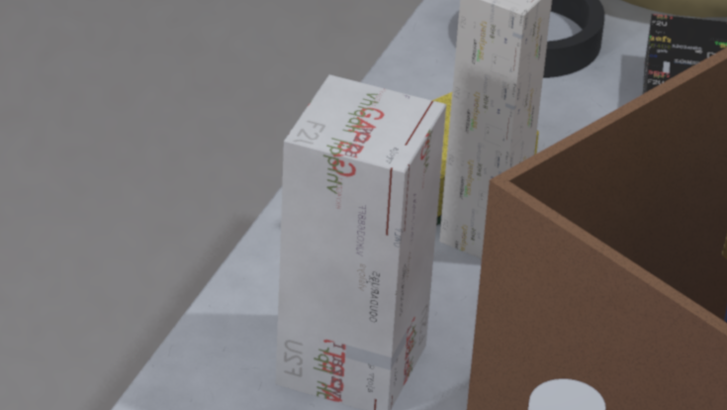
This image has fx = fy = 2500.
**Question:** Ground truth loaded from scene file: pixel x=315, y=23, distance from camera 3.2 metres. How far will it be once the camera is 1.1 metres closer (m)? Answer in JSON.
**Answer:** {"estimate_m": 2.1}

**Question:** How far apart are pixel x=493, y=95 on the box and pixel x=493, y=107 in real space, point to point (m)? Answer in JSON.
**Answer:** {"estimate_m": 0.01}

